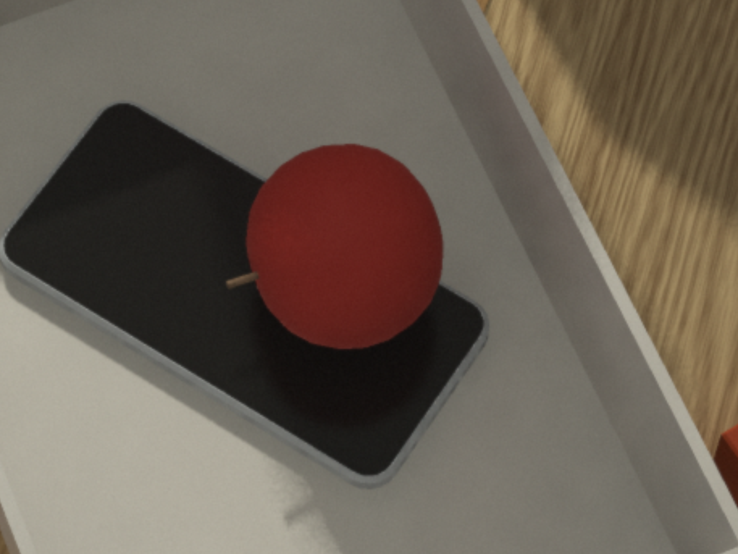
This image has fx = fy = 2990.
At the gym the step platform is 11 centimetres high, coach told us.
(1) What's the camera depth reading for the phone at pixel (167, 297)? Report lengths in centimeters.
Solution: 98.4 centimetres
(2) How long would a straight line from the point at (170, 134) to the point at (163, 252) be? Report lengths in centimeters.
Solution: 4.4 centimetres
